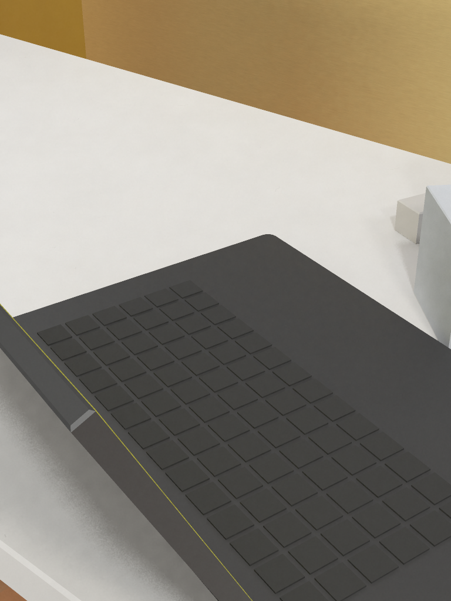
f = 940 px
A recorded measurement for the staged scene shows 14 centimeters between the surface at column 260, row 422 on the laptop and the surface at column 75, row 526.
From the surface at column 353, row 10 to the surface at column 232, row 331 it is 96 centimeters.
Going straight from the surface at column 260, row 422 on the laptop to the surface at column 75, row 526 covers 14 centimeters.
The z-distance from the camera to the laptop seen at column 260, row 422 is 63 centimeters.
